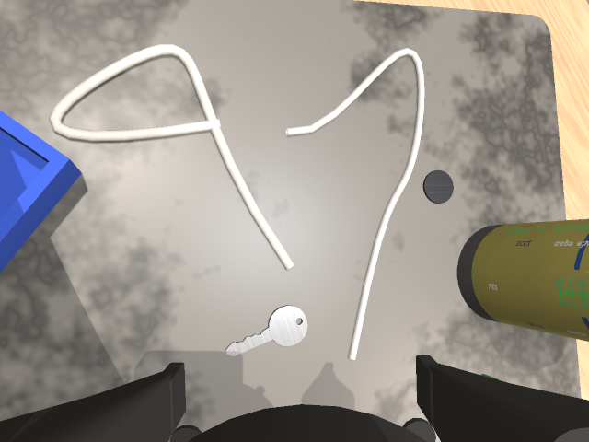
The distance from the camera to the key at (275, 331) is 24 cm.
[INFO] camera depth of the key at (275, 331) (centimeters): 24
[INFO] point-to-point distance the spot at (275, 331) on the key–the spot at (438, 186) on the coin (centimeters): 11.9
